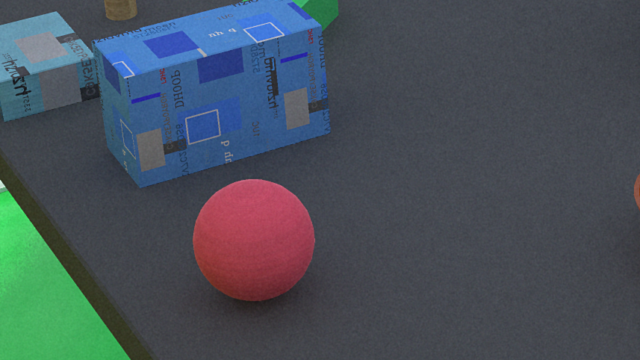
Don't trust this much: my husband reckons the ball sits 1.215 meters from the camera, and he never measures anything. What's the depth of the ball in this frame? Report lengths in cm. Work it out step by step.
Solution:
Real size ≈ 6.5 cm
Endpoints: (210, 283), (296, 197)
Size in the image = √((296 − 210)² + (283 − 197)²) = 122 px
Focal length ≈ 1800 px
Distance = focal length × real size ÷ size in the image = 1800 × 6.5 ÷ 122 = 95.9 cm
